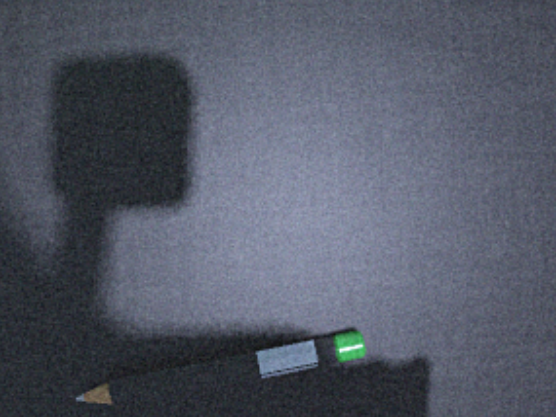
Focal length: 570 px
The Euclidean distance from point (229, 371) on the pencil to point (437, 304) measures 0.08 metres.
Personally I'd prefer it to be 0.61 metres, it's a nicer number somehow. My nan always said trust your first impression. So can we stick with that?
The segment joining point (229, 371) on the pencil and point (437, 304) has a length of 0.08 metres.
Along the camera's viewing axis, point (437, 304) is 0.2 metres out.
